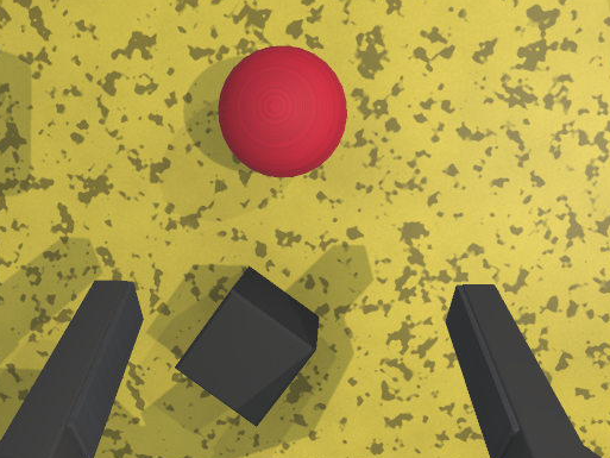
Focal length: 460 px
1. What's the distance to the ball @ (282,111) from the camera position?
12.2 centimetres or so.
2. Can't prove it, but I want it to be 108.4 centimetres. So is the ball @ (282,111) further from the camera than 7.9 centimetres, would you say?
yes
